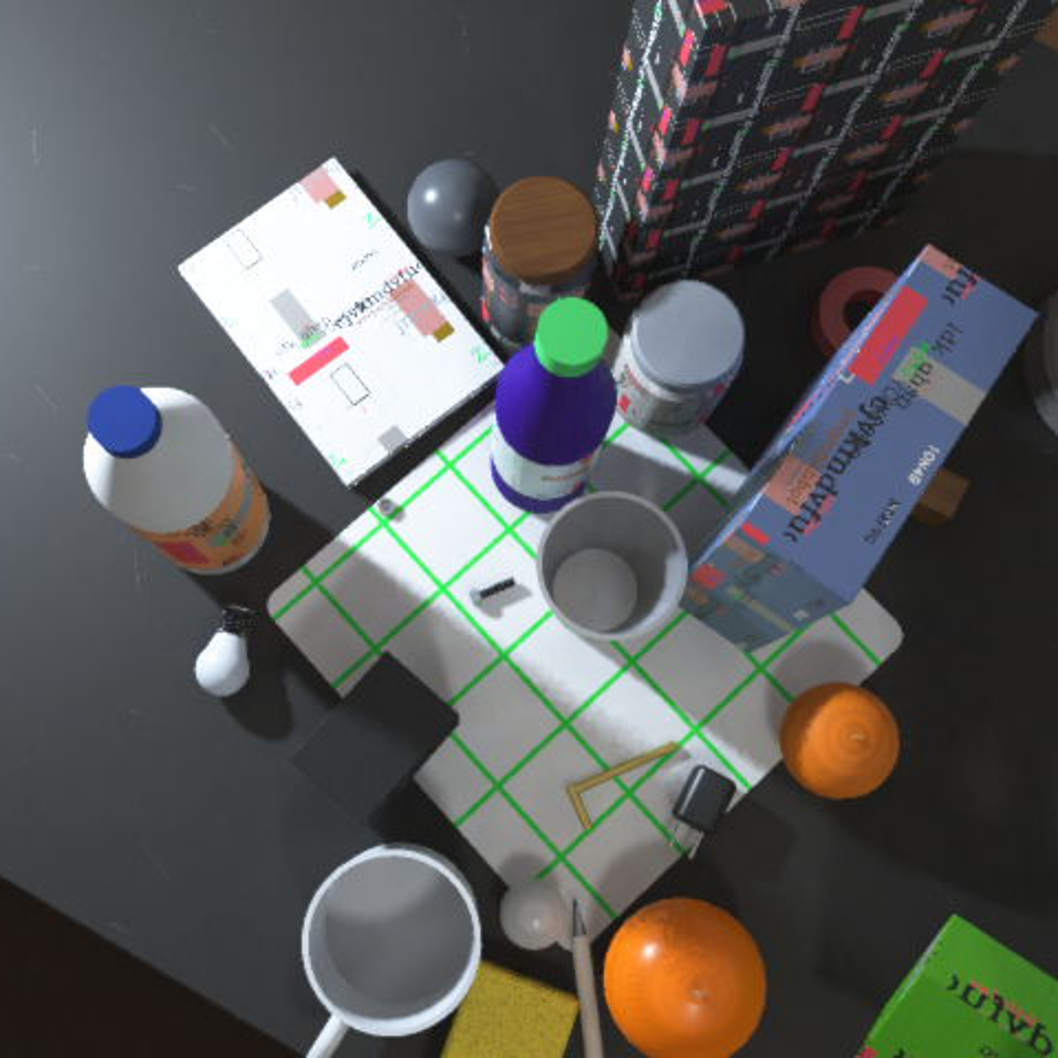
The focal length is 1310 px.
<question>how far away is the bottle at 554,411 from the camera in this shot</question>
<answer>61.1 cm</answer>
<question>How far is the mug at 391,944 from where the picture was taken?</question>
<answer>72.5 cm</answer>
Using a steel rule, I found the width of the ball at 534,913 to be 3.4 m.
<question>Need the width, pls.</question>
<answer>About 3.4 cm, going by the photo. Is 3.4 m a typo?</answer>
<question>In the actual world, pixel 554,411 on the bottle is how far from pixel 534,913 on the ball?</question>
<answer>27.3 cm</answer>
